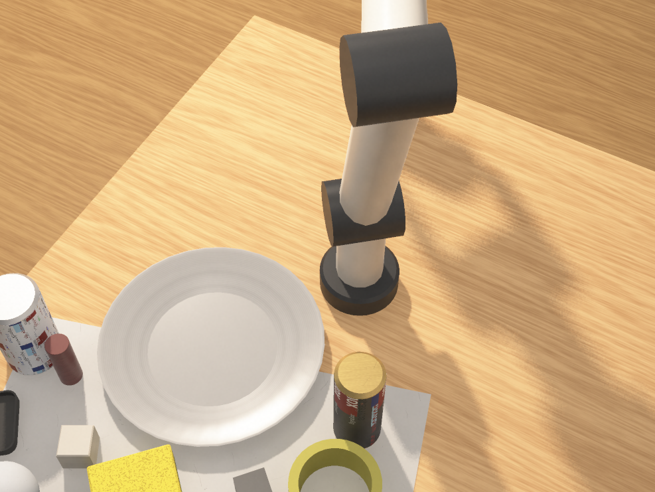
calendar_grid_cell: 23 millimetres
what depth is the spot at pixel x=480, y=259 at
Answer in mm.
1220
